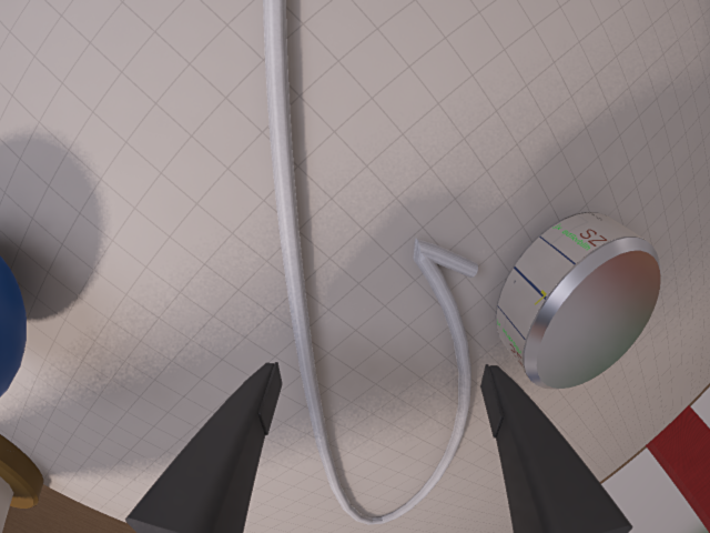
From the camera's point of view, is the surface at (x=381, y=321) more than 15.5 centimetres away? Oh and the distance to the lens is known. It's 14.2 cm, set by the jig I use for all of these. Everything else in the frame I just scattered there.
nope
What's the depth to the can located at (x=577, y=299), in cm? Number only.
11.5
